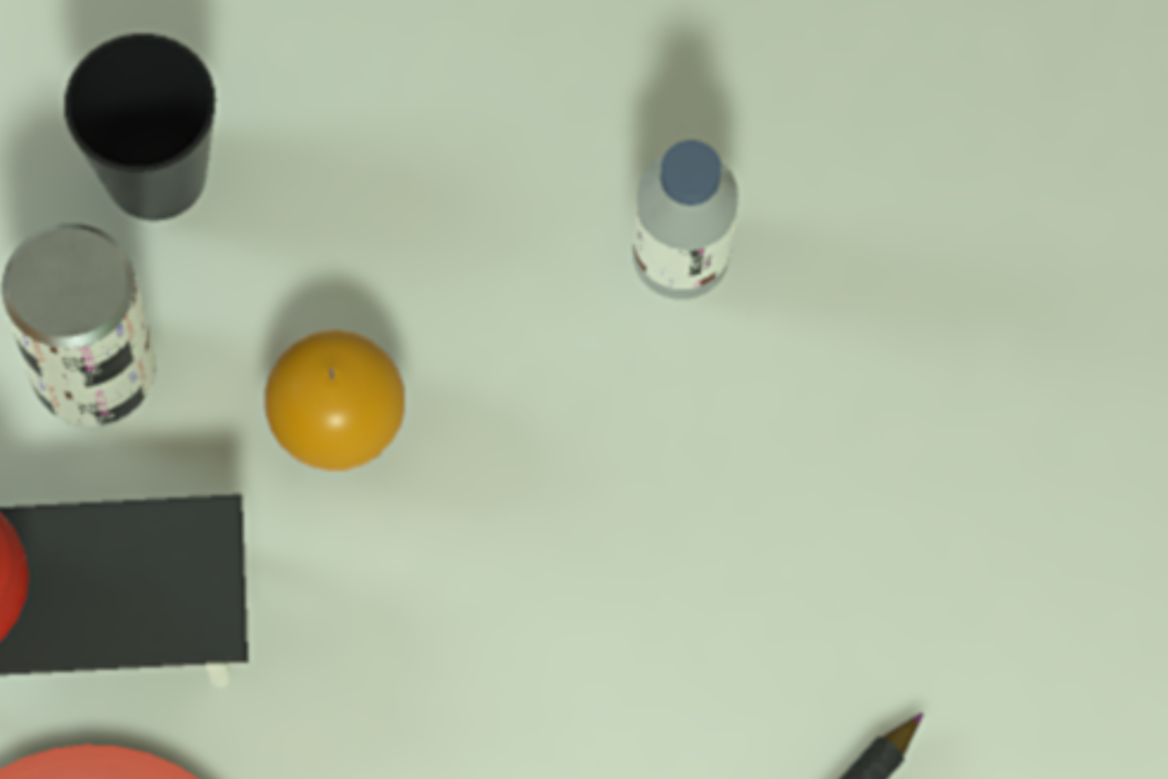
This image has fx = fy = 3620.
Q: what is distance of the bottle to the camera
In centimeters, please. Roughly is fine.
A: 181 centimeters, roughly.
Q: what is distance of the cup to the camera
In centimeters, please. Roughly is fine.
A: It's 192 centimeters away.
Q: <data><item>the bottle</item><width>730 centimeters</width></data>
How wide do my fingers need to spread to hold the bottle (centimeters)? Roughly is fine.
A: Roughly 5 centimeters. The 730 centimeters figure must have the wrong number or unit.
